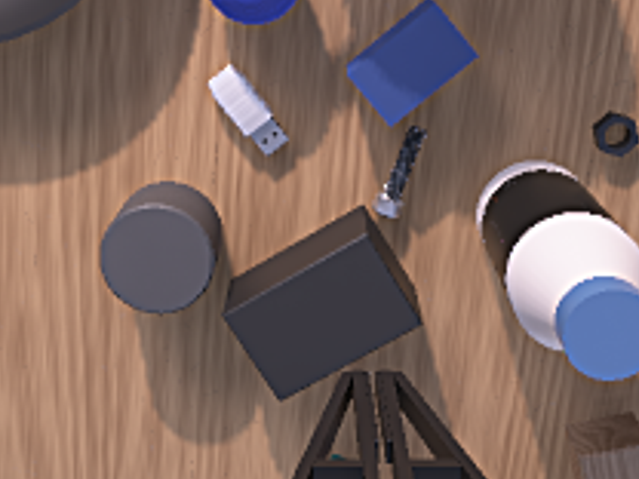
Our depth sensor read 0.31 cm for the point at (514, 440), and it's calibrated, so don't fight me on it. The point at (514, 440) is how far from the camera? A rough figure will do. It looks closer to 49 cm, so I'd double-check that 0.31 cm.
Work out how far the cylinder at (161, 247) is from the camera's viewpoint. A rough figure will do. The cylinder at (161, 247) sits about 42 cm away.
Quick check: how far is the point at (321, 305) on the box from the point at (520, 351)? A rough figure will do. Just about 11 cm.
